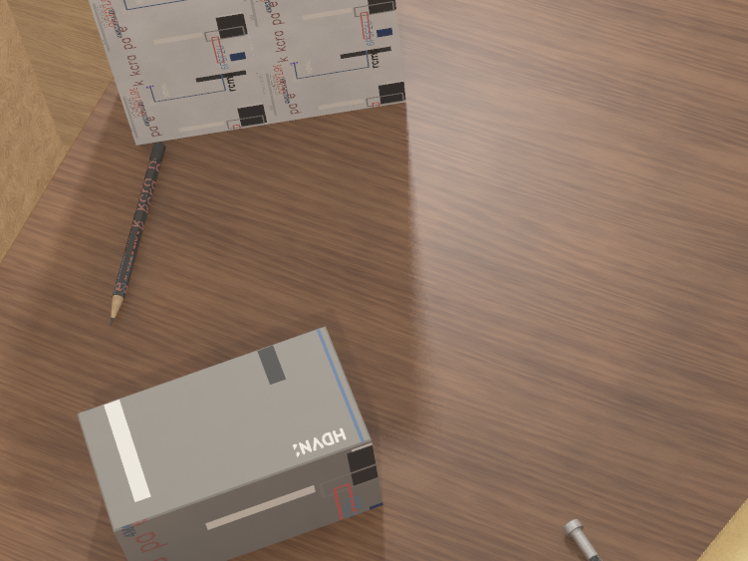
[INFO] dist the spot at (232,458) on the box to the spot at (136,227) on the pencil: 20 centimeters
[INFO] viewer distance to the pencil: 102 centimeters
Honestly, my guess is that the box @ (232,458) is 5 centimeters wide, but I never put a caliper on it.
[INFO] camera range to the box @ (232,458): 87 centimeters
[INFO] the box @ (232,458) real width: 13 centimeters
